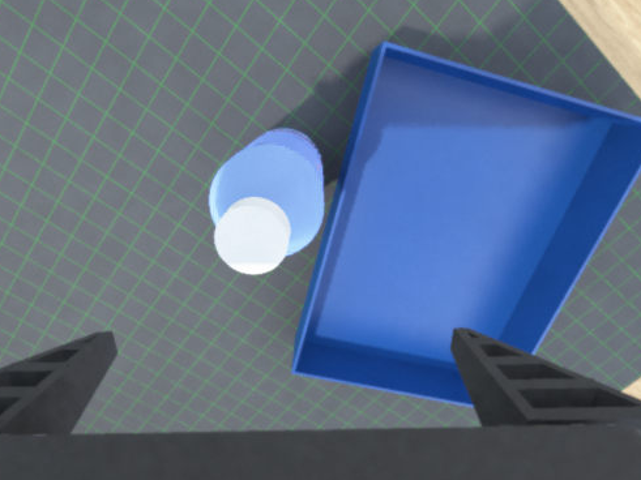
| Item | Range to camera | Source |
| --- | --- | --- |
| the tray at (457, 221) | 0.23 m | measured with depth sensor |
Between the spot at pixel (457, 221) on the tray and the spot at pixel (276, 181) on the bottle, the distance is 0.147 m.
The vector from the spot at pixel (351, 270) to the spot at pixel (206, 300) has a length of 0.103 m.
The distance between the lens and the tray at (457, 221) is 0.23 m.
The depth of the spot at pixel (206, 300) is 0.253 m.
